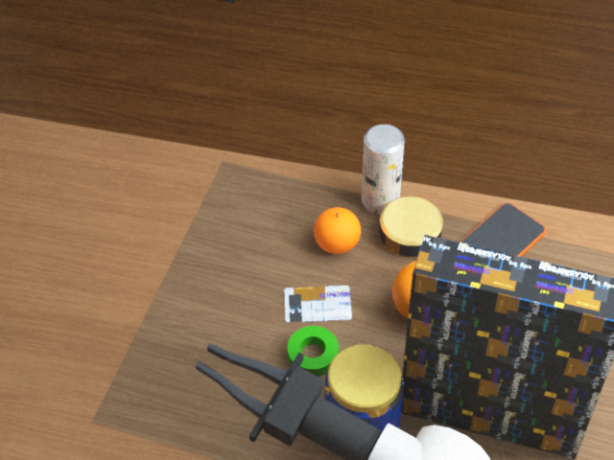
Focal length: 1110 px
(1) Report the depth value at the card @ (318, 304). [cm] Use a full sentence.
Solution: The distance between the lens and the card @ (318, 304) is 145.5 cm.
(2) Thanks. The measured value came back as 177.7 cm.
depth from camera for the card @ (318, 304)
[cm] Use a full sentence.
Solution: The card @ (318, 304) is at a depth of 177.7 cm.
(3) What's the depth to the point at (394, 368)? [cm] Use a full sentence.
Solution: The camera sees the point at (394, 368) at a depth of 151.5 cm.
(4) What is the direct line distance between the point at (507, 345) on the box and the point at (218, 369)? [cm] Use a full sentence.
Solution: A straight line from the point at (507, 345) on the box to the point at (218, 369) would be 48.4 cm long.
